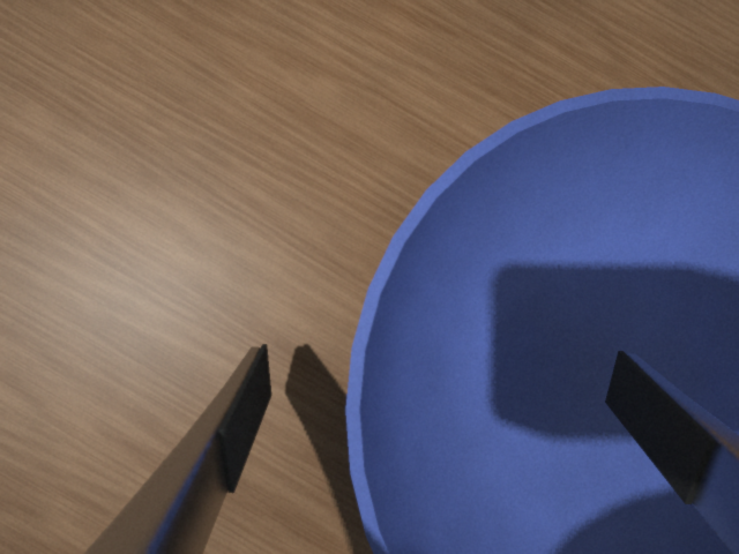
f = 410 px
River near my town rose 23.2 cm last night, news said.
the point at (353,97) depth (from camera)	12.6 cm.
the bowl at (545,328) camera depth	11.8 cm.
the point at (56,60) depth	12.1 cm.
